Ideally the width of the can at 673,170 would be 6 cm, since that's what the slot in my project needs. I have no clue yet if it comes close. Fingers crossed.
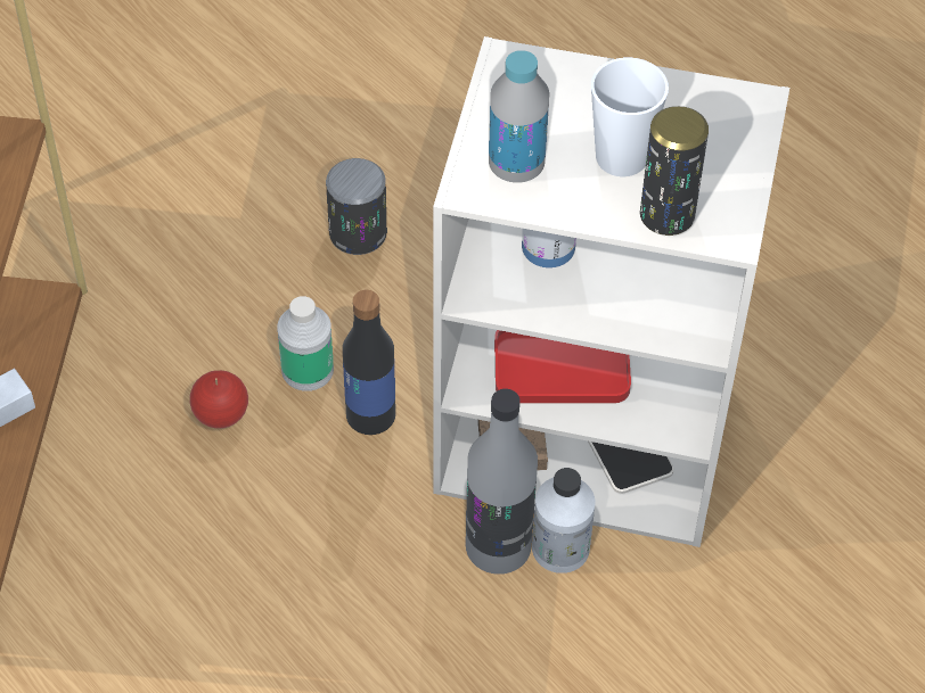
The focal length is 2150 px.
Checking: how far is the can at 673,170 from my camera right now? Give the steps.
True size ≈ 5.1 cm
Endpoints: (645, 166), (701, 174)
Size in pixels = sqrt((701 - 645)^2 + (174 - 166)^2) = 57 px
Distance from the camera = focal length * true size / size in pixels = 2150 * 5.1 / 57 = 192.4 cm
